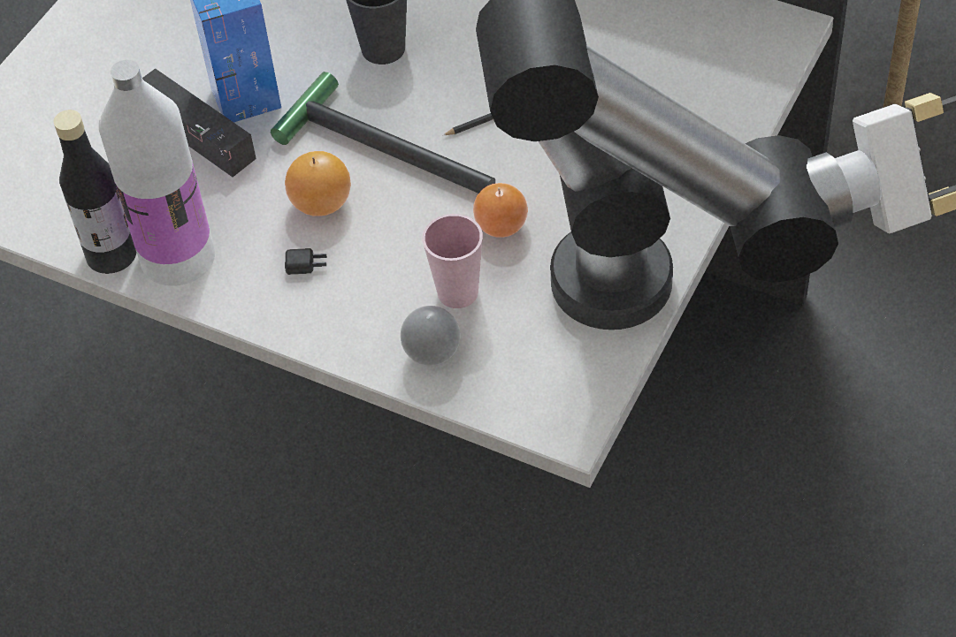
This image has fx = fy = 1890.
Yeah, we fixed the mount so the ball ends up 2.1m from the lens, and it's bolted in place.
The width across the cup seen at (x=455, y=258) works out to 0.06m.
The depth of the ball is 2.1m.
